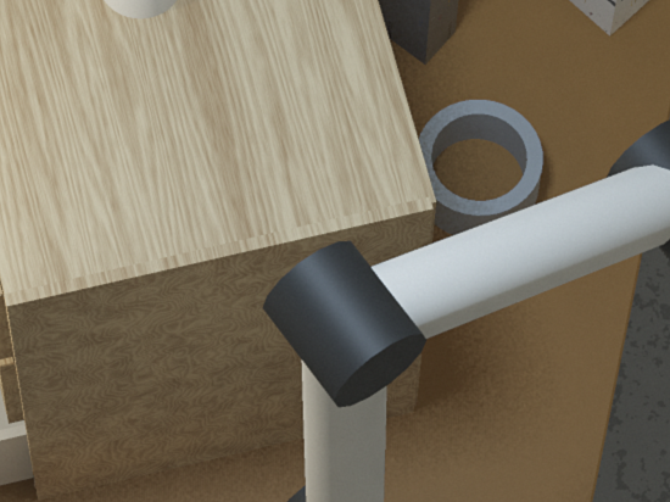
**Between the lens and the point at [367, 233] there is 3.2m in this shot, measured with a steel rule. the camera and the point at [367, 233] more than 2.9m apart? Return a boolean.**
true

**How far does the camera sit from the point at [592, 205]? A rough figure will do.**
3.1m

